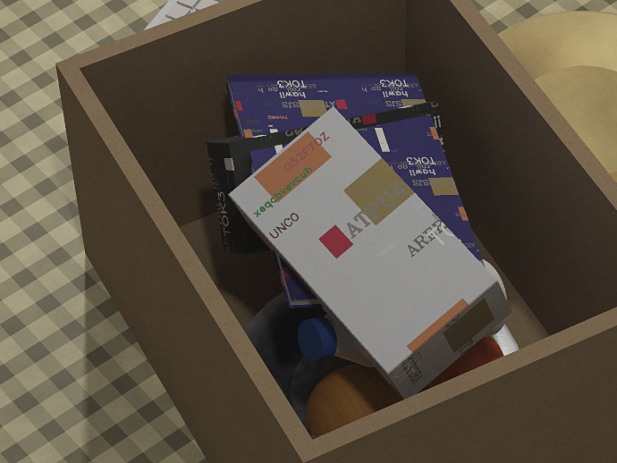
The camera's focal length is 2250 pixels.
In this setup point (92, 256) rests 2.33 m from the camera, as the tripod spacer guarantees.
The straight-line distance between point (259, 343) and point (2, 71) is 0.5 m.
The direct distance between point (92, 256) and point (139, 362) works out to 0.13 m.
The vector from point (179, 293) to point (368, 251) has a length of 0.18 m.
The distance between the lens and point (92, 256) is 2.33 m.
